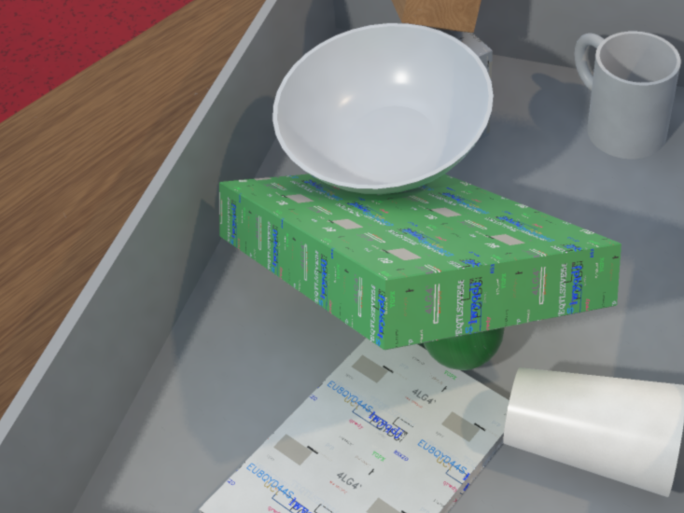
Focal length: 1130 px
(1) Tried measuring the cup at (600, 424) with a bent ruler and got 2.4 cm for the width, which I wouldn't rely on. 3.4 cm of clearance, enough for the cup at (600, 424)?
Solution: no
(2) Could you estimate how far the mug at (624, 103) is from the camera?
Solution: roughly 90.4 cm
